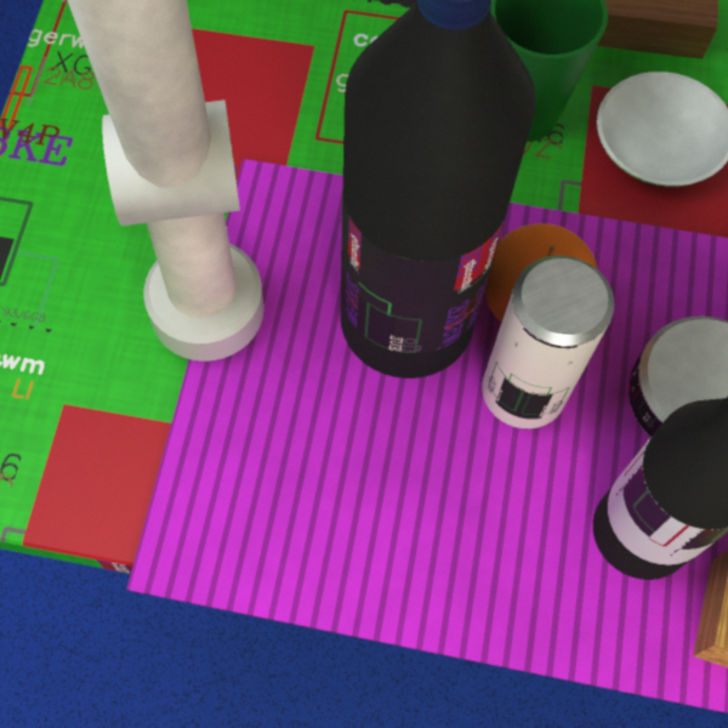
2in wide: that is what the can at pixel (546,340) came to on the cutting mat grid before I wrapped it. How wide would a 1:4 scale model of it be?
0.5in

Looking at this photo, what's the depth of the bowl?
30.9in

